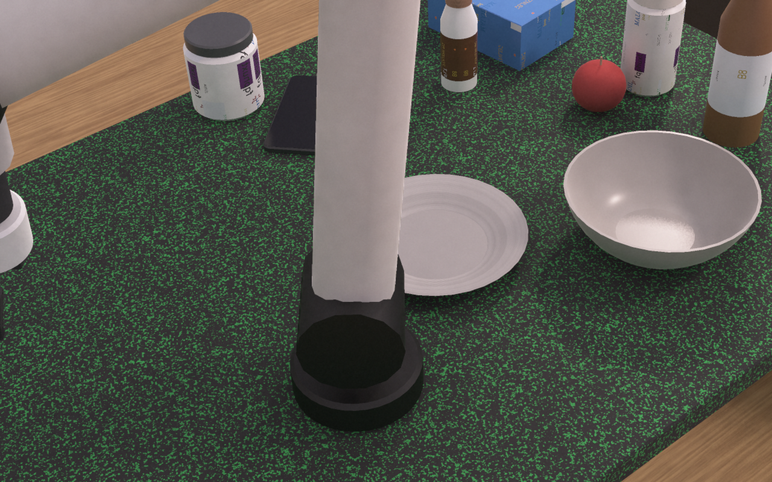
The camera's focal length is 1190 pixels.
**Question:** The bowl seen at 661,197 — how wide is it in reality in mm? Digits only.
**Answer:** 182

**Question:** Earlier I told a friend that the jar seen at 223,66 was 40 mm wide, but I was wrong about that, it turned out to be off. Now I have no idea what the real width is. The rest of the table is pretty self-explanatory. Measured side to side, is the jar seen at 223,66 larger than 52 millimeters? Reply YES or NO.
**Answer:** YES

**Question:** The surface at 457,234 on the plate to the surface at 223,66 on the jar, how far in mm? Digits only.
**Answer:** 332

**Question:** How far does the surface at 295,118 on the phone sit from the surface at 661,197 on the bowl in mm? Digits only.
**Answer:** 416

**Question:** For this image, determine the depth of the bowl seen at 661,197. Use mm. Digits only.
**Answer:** 1206

